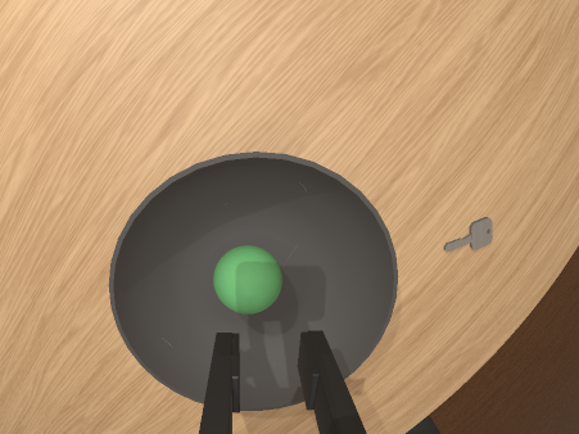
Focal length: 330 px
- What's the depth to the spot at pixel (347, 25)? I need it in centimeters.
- 19.7 centimetres
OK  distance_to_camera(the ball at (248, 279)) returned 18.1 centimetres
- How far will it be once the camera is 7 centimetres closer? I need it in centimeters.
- 11.1 centimetres
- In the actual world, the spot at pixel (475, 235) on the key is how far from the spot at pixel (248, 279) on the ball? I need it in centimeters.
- 19.2 centimetres
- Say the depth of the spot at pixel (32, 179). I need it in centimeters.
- 18.5 centimetres
